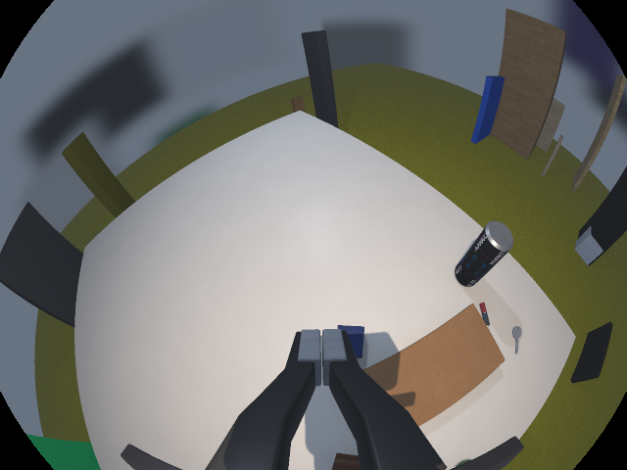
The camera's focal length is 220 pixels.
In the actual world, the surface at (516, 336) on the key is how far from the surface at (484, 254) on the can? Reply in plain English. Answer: I get 19.6 centimeters.
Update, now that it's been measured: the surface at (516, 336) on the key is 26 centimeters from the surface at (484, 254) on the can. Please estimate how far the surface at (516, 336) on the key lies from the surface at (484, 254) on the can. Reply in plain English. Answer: It comes to 26 centimeters.
